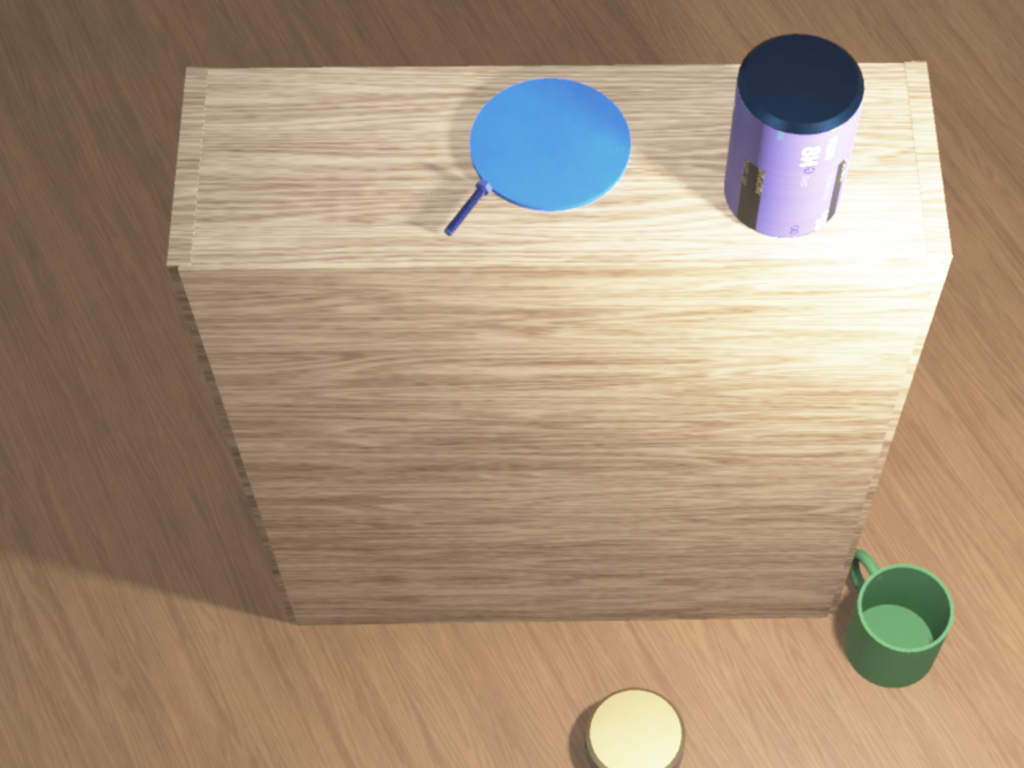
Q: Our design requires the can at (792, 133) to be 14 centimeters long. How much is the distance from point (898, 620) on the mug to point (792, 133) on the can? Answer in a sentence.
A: A straight line from point (898, 620) on the mug to point (792, 133) on the can would be 67.6 centimeters long.
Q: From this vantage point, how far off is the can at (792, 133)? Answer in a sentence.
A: The can at (792, 133) sits 104.4 centimeters from the camera.
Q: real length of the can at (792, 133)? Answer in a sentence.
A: The longest visible dimension of the can at (792, 133) is 12.5 centimeters.
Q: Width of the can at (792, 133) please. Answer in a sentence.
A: The can at (792, 133) measures 7.2 centimeters across.
